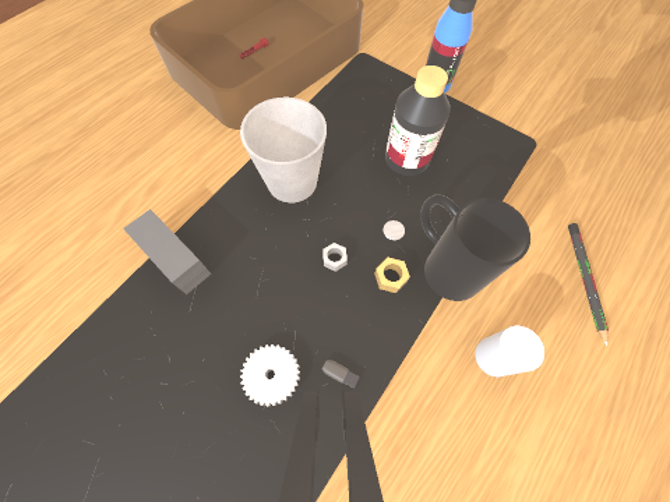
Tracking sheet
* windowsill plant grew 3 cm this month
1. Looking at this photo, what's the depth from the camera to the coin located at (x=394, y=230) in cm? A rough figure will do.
~42 cm
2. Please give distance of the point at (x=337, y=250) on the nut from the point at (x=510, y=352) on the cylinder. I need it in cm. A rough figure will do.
~20 cm
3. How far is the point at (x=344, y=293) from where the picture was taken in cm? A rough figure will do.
~40 cm
